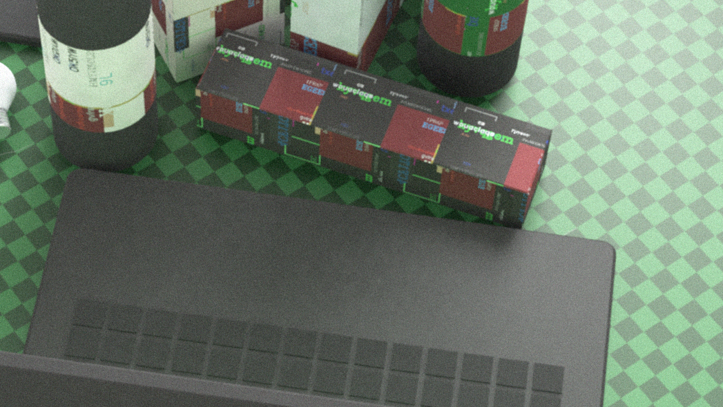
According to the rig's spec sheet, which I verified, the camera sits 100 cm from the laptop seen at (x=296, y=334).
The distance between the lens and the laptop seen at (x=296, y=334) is 100 cm.
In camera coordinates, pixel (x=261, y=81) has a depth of 104.8 cm.
